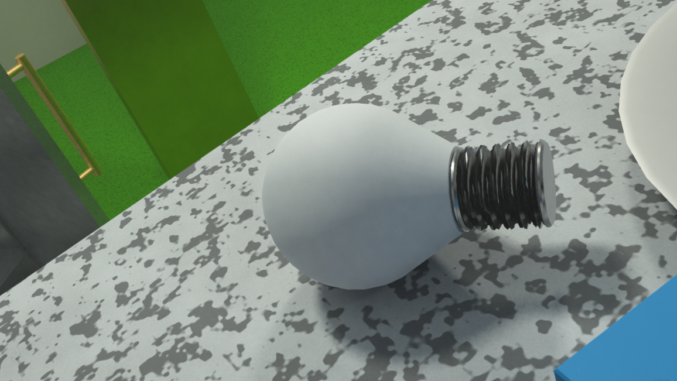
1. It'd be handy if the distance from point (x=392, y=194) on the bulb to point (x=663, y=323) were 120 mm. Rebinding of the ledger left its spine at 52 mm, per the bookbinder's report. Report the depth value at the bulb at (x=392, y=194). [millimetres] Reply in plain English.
I'd estimate 205 mm.
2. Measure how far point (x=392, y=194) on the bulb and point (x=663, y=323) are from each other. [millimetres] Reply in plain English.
The distance is about 91 mm.
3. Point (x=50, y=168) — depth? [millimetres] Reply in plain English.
That's 814 mm.
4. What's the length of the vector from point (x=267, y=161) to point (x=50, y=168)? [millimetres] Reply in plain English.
About 574 mm, straight-line.
